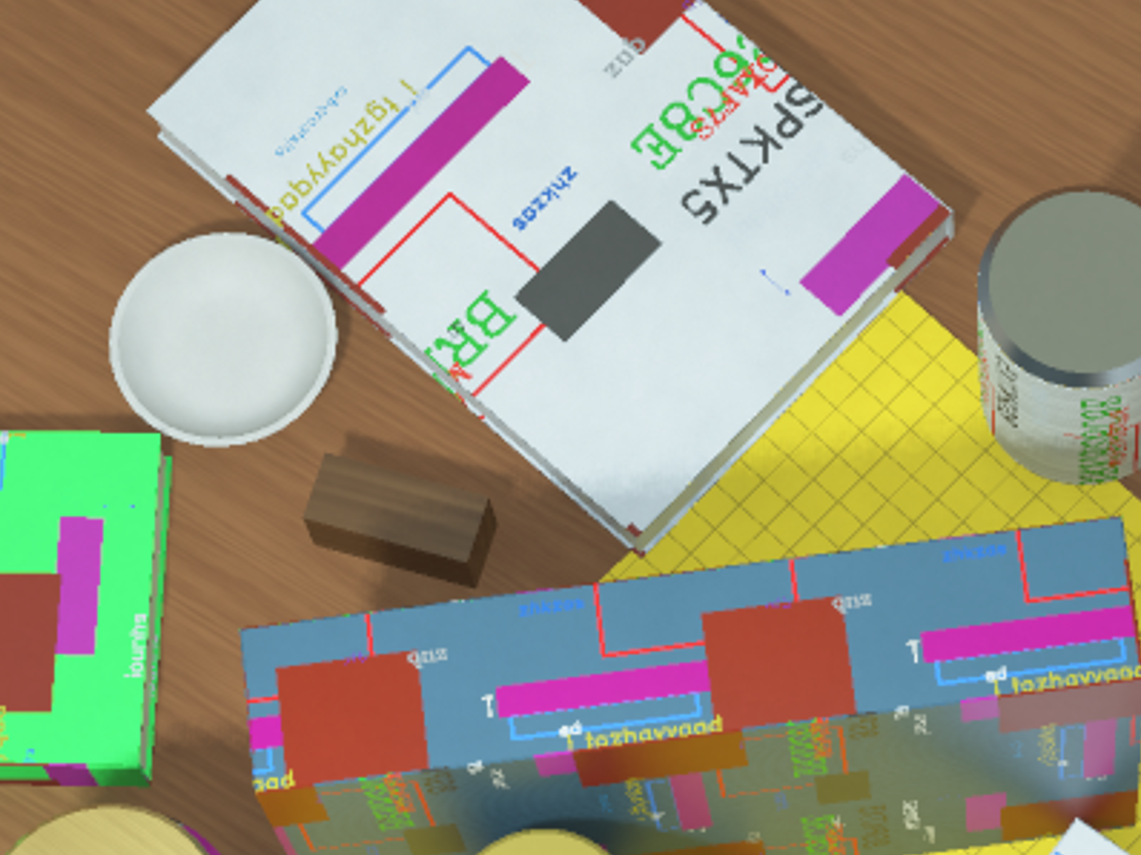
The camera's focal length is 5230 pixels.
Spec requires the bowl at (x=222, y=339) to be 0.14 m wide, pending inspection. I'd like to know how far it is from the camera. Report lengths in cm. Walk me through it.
True size ~ 8.0 cm
Edges: (110, 339), (333, 339)
Size in the image = 333 - 110 = 223 px
Distance from the camera = focal length * true size / size in the image = 5230 * 8.0 / 223 = 187.6 cm
